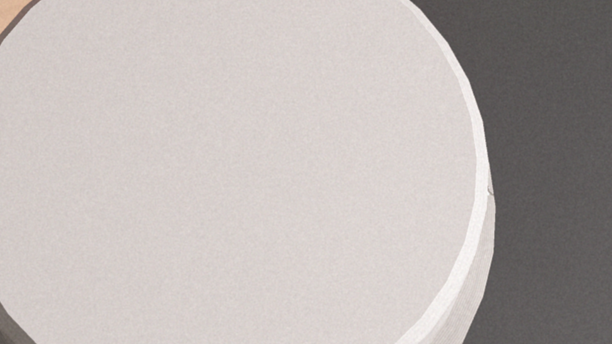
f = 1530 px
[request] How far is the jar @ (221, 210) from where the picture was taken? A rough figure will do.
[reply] About 22 centimeters from the camera.
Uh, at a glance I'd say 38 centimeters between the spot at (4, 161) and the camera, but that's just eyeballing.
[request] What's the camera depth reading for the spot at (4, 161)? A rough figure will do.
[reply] That's 23 centimeters.
